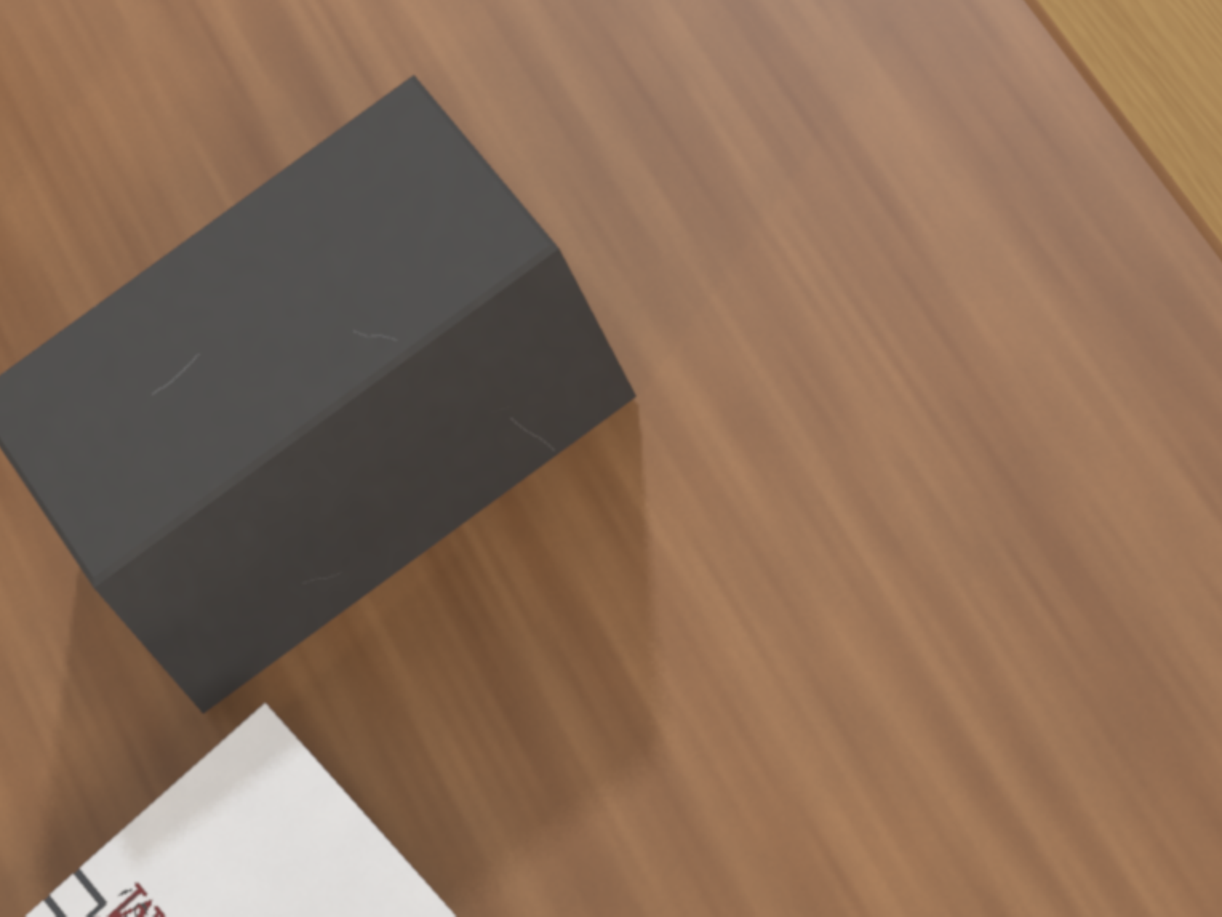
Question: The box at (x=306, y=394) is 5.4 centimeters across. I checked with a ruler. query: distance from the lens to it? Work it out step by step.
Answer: Actual size ≈ 5.4 cm, as given
Edge pixels: (77, 562), (540, 225)
Size in the image = √((540 − 77)² + (562 − 225)²) = 573 px
Focal length ≈ 3660 px
Depth = focal length × actual size / size in the image = 3660 × 5.4 / 573 = 34.5 cm
